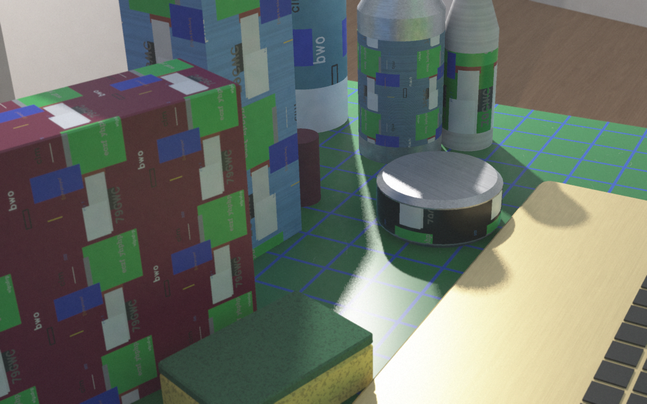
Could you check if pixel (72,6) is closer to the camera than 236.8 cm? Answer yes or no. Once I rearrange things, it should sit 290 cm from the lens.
Yes.
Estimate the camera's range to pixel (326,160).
Around 71.6 cm.
